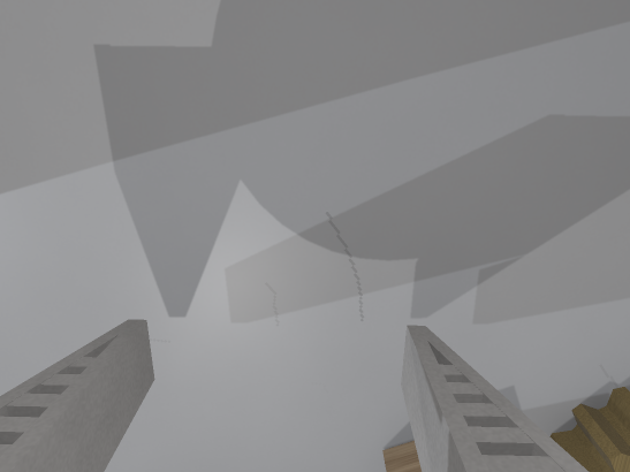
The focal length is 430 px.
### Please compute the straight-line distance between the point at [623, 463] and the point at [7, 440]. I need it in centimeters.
13.9 cm

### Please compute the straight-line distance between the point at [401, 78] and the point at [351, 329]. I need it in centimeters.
6.6 cm

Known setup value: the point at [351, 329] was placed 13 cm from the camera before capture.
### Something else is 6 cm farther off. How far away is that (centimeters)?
19 cm

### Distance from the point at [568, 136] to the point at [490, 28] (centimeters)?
3.5 cm

